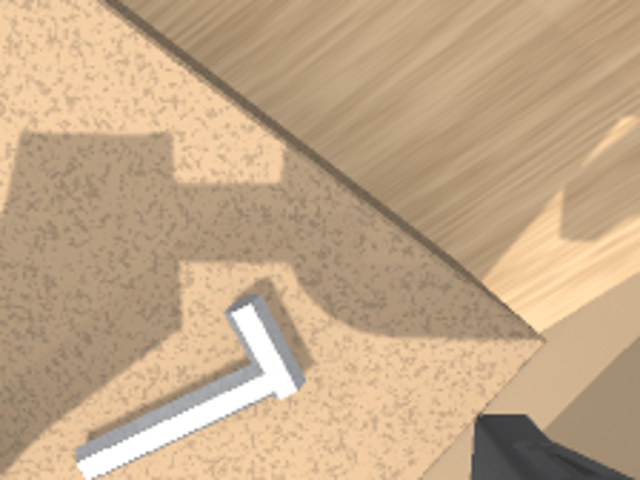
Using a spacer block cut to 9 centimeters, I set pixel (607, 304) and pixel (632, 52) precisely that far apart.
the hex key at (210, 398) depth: 17 centimeters
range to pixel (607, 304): 29 centimeters
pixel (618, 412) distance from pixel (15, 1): 26 centimeters
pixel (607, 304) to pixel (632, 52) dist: 9 centimeters
